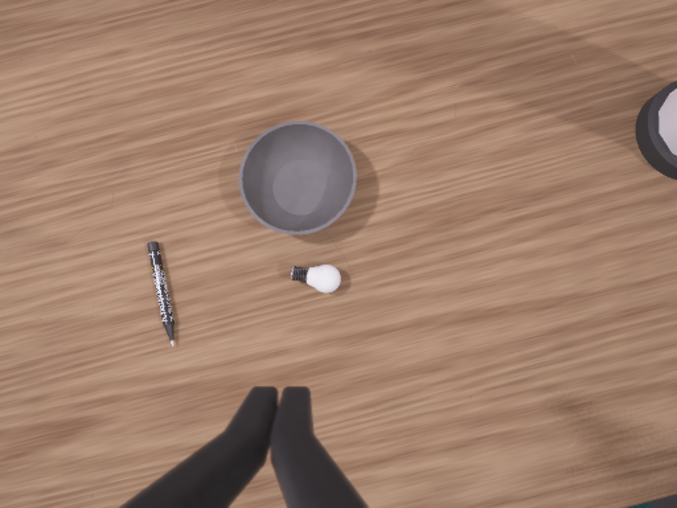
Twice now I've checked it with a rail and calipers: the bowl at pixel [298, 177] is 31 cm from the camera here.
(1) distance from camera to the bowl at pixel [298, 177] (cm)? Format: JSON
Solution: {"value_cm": 31}
